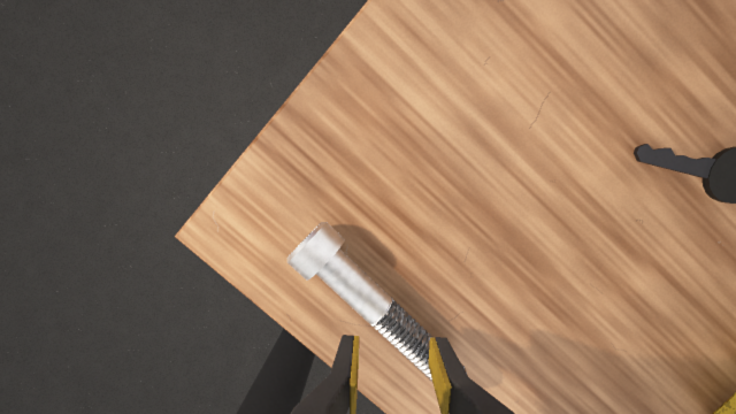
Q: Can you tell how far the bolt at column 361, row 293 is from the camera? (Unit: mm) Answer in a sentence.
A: The range from the camera to the bolt at column 361, row 293 is 134 mm.
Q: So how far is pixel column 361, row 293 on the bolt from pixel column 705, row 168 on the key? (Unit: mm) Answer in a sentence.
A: Measured point to point, pixel column 361, row 293 on the bolt and pixel column 705, row 168 on the key are 161 mm apart.
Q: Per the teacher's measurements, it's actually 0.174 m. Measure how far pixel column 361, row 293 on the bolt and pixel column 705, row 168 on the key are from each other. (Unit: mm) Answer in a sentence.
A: In the real scene, pixel column 361, row 293 on the bolt and pixel column 705, row 168 on the key are separated by 174 mm, point to point.
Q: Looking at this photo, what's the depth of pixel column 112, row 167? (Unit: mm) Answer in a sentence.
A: The distance between the lens and pixel column 112, row 167 is 1085 mm.
